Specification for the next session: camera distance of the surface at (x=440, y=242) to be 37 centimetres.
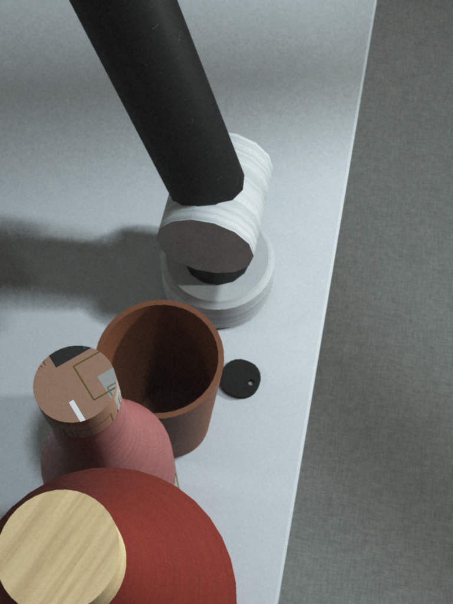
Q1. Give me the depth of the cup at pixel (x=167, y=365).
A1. approximately 54 centimetres

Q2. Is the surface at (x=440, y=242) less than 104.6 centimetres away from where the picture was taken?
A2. no

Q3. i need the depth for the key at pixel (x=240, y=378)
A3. approximately 56.7 centimetres

